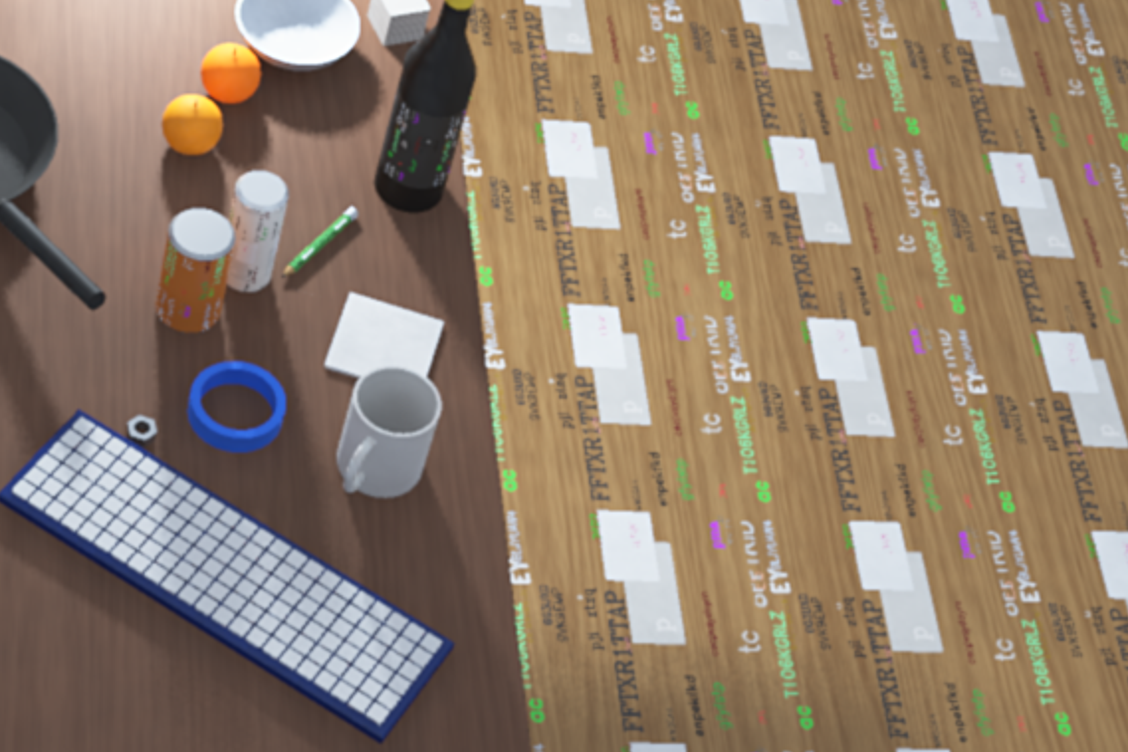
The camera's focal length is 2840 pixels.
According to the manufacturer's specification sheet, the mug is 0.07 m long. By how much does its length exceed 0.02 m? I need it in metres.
0.05 m
